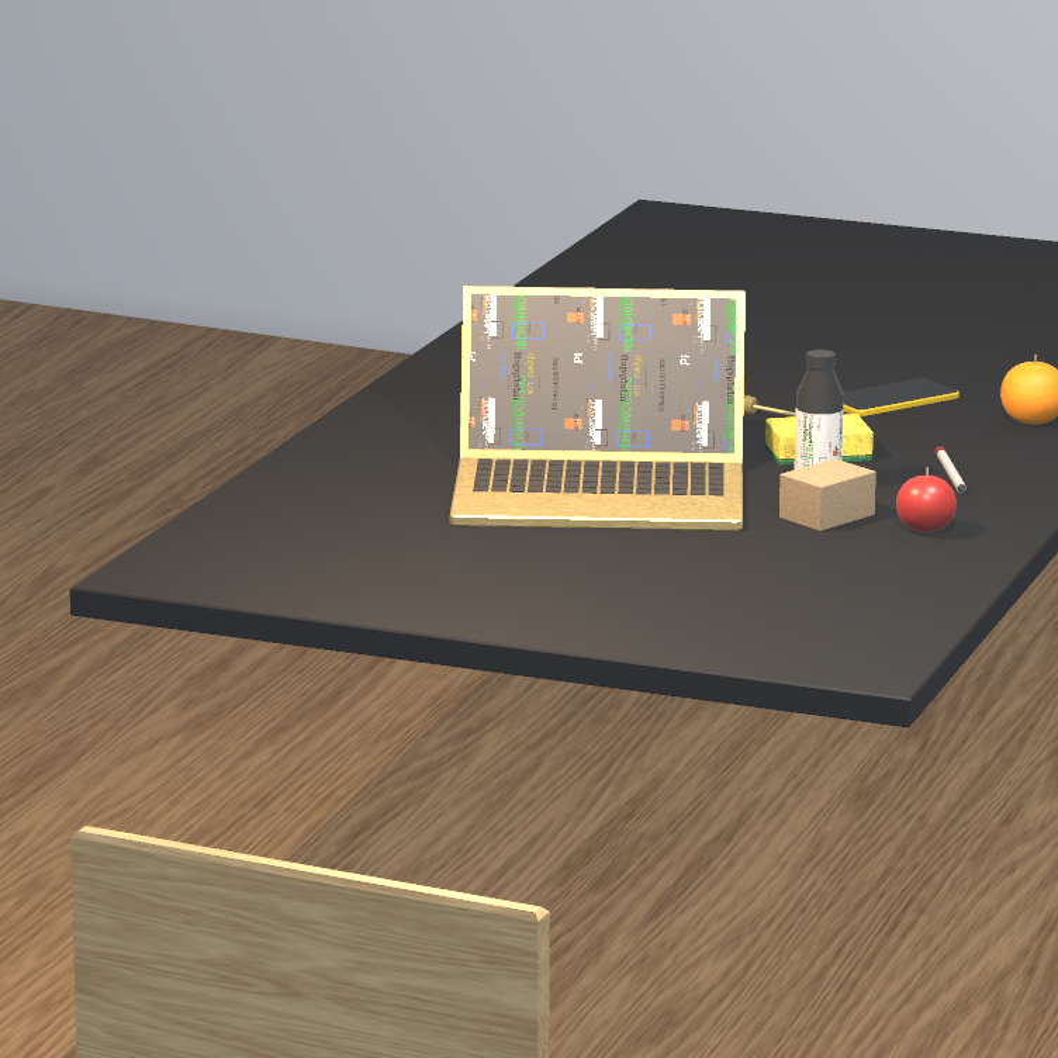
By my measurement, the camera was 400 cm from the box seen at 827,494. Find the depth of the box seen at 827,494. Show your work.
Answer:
Distance = 400.0 cm (as stated)
No estimate is needed, so the answer is 400.0 cm.
